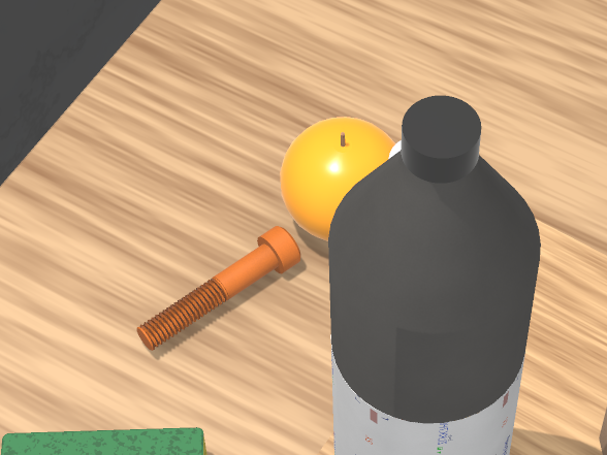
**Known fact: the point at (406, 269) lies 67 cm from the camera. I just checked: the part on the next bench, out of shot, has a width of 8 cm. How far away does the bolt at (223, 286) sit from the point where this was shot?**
The depth is 95 cm.

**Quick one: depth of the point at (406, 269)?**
That's 67 cm.

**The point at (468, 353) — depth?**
The camera is 70 cm from the point at (468, 353).

